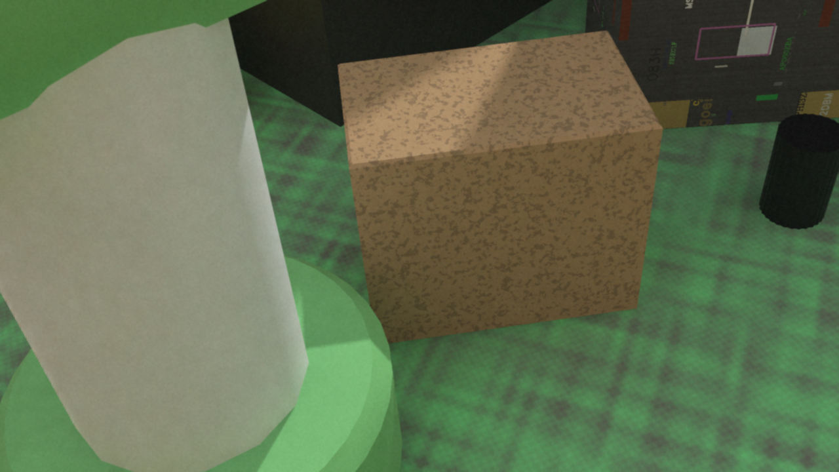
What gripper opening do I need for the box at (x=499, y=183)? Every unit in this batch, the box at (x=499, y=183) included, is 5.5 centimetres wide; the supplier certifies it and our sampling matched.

5.5 centimetres

